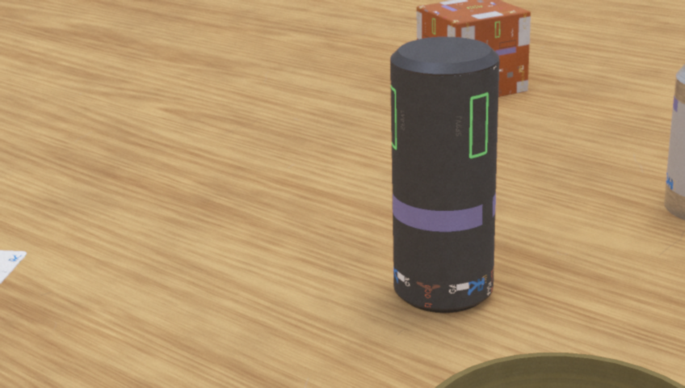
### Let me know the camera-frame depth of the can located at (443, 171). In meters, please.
0.532

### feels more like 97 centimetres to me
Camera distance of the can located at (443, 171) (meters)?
0.532

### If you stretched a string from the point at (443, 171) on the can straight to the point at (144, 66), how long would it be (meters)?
0.515

